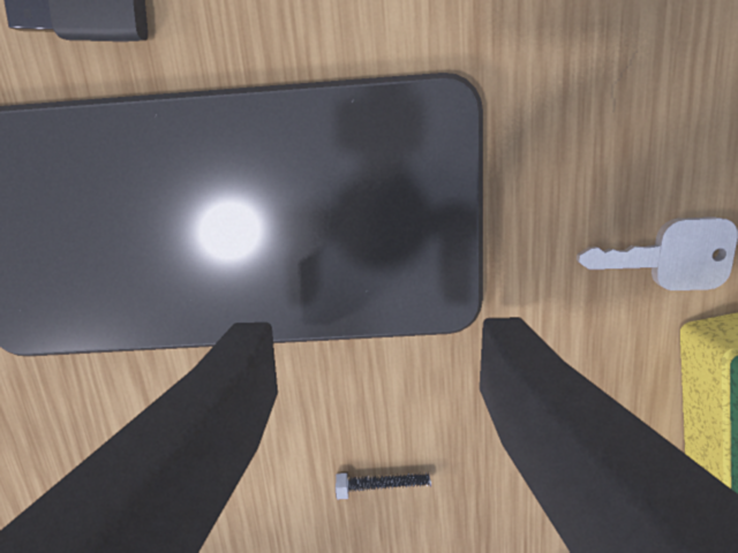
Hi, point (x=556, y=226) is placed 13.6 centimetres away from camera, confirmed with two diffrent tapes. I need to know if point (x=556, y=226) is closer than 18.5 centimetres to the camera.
yes
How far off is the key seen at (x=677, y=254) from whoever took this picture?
approx. 13.4 centimetres
